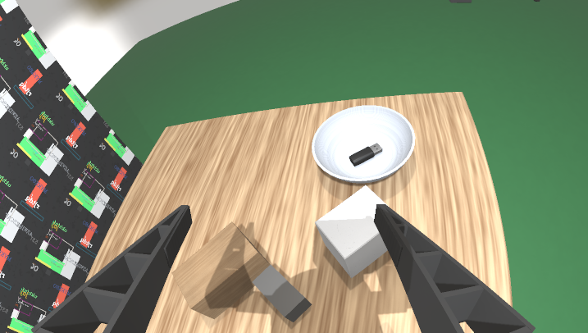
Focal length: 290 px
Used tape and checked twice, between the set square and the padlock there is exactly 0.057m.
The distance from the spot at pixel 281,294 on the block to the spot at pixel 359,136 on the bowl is 0.212m.
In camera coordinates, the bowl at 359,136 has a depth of 0.353m.
